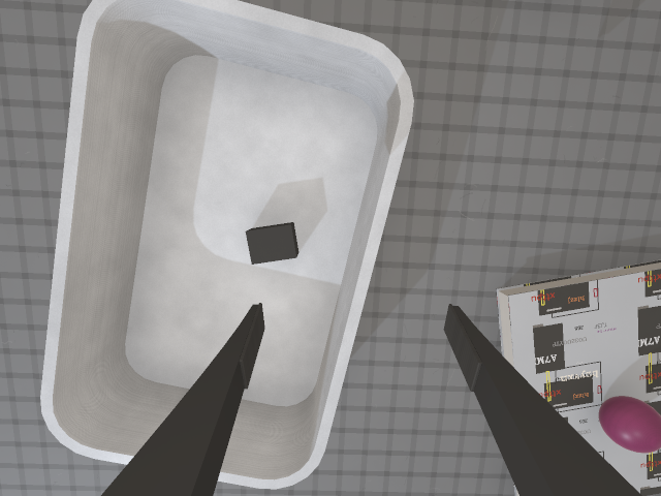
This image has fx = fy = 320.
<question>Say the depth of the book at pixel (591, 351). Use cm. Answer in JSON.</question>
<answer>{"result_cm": 26.6}</answer>
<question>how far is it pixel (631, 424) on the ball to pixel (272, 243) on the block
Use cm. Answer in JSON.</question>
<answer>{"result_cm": 30.2}</answer>
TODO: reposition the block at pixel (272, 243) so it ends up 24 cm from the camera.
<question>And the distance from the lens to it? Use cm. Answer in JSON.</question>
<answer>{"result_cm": 23.8}</answer>
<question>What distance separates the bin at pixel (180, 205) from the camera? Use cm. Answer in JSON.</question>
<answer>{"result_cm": 25.4}</answer>
